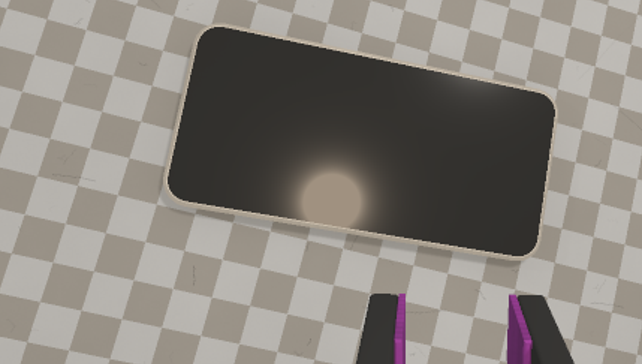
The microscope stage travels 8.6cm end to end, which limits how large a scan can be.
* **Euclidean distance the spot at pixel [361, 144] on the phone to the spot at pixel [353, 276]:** 5cm.
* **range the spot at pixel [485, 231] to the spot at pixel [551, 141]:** 5cm.
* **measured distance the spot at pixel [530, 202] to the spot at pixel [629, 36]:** 9cm.
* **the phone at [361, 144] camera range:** 25cm.
